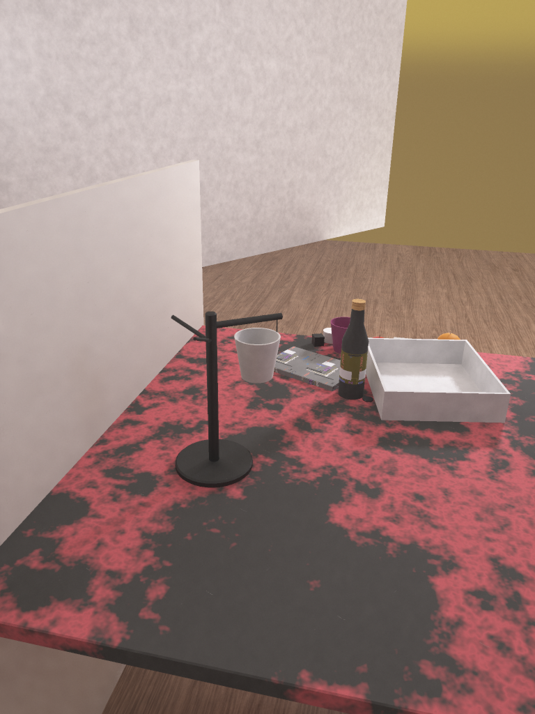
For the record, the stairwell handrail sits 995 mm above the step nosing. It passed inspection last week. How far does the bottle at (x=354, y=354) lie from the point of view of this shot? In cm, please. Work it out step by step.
Real span ~ 5.8 cm
Edge pixels: (341, 348), (367, 350)
Span in the image = sqrt((367 - 341)**2 + (350 - 348)**2) = 26 px
Focal length ~ 570 px
Depth = focal length * real span / span in the image = 570 * 5.8 / 26 = 127.2 cm
